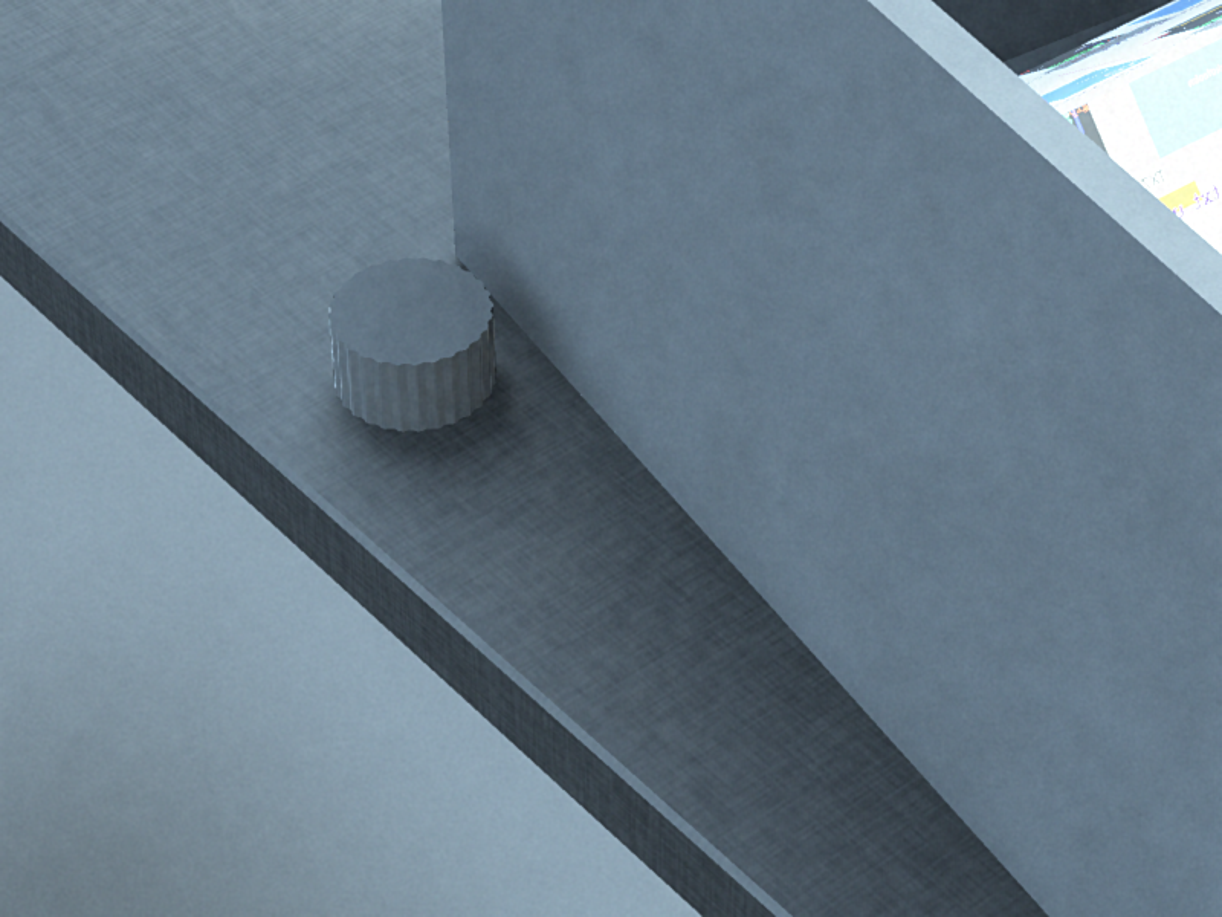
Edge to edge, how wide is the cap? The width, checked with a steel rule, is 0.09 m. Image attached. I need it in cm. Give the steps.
Real size = 9.0 cm (from the question)
So the width is 9.0 cm.
